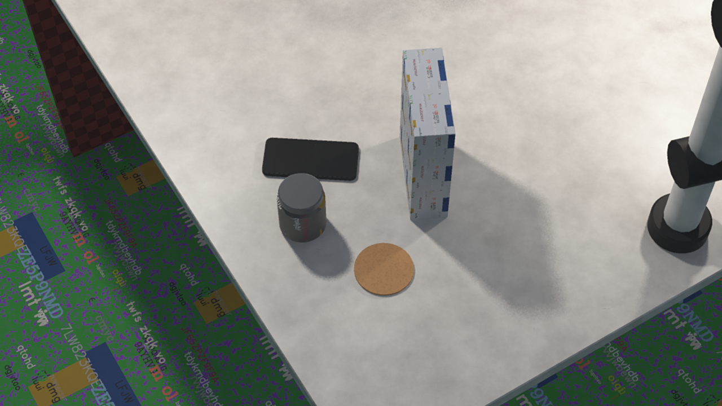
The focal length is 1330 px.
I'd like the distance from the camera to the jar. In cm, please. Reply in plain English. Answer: The jar is at a depth of 203 centimetres.
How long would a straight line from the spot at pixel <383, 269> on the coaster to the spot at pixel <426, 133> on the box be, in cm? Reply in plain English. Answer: The distance from the spot at pixel <383, 269> on the coaster to the spot at pixel <426, 133> on the box is 25 centimetres.
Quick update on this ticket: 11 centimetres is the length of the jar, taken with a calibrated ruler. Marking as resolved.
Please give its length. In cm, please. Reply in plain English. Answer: The longest visible dimension of the jar is 11 centimetres.
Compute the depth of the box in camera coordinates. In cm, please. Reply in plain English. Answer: Along the camera's viewing axis, the box is 192 centimetres out.
